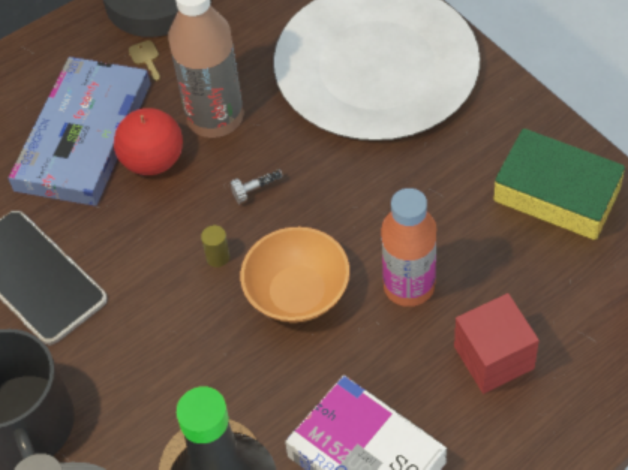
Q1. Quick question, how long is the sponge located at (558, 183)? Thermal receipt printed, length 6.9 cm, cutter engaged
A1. Roughly 11.1 cm

